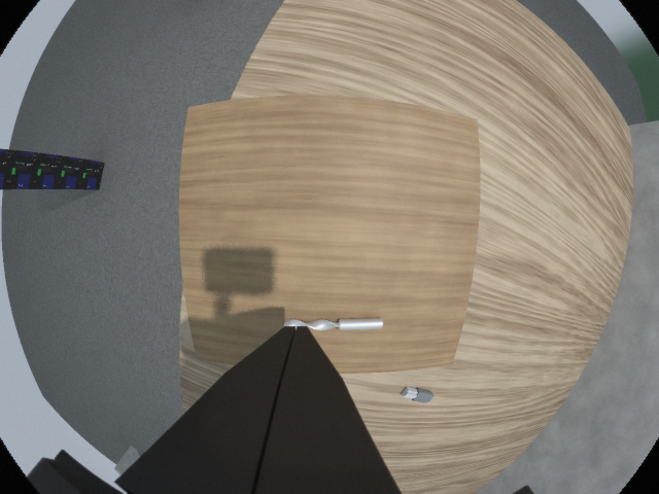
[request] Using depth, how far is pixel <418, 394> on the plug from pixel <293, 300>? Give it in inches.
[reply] 7.4
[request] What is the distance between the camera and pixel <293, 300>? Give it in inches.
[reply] 8.6
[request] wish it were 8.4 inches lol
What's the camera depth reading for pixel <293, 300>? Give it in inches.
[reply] 8.6
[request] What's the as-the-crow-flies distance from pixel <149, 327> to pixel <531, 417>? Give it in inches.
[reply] 64.8
